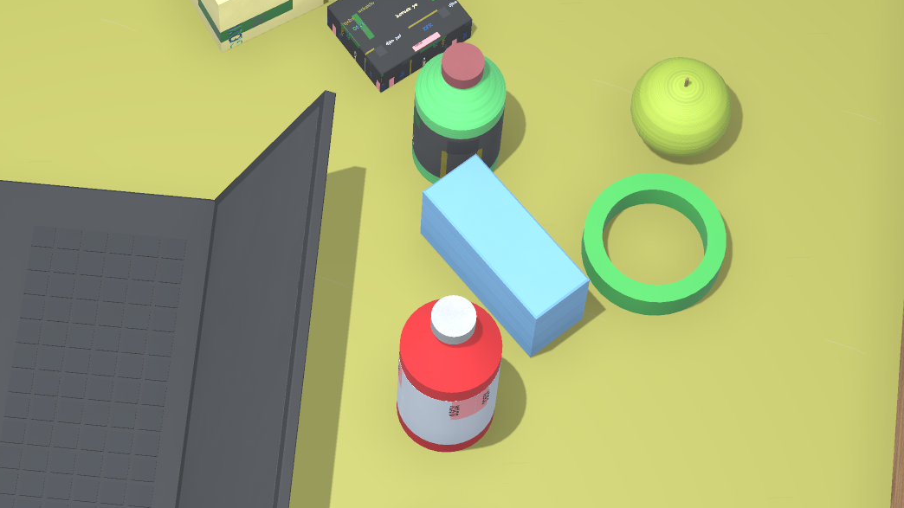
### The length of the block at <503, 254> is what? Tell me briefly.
Roughly 0.14 m at its longest.

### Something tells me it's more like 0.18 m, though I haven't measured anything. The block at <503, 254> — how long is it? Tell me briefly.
around 0.14 m

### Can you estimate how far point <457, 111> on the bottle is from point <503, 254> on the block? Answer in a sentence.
My estimate is 0.11 m.

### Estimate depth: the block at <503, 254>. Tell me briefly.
Around 2.09 m.

